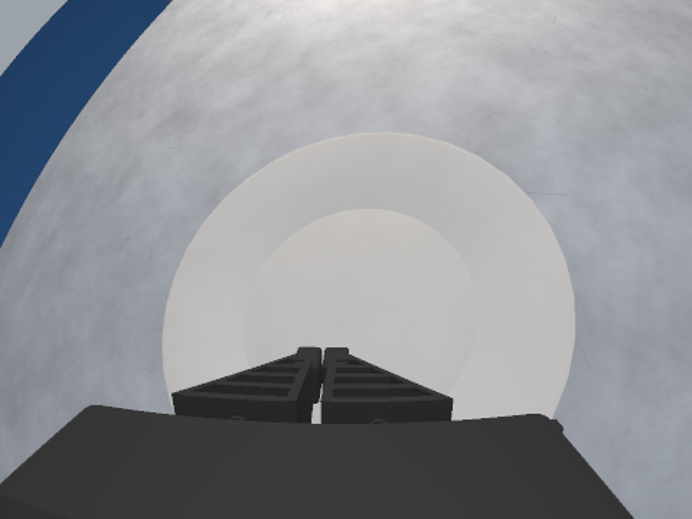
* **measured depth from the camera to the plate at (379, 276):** 26.2 centimeters
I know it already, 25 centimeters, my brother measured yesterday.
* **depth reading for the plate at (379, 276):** 25 centimeters
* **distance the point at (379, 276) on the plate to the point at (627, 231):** 16.2 centimeters
